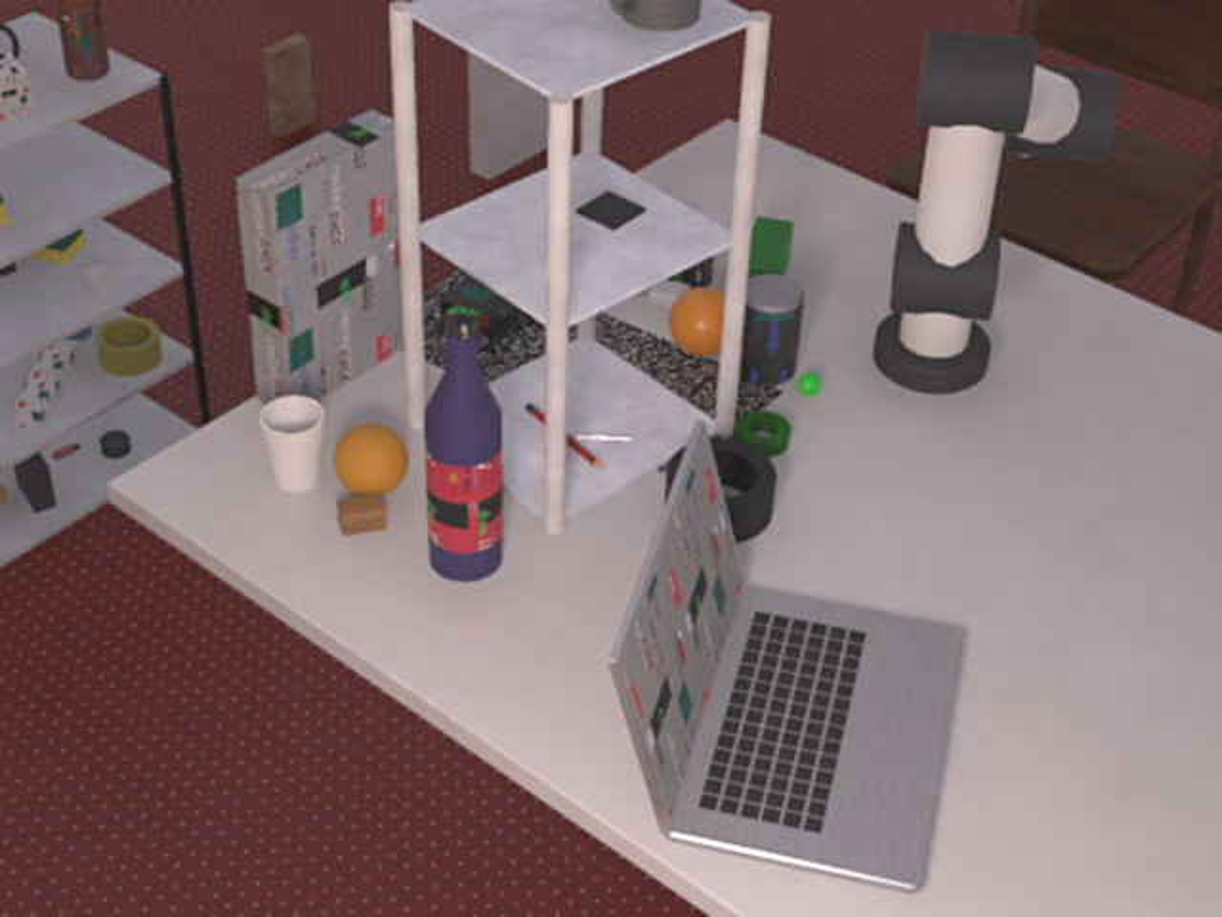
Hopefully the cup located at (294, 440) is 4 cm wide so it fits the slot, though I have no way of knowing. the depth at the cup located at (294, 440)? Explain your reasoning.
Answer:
True size ≈ 5.7 cm
Endpoints: (266, 444), (321, 444)
Size in the image = 321 - 266 = 55 px
Focal length ≈ 1990 px
Depth = focal length × true size / size in the image = 1990 × 5.7 / 55 = 206.2 cm
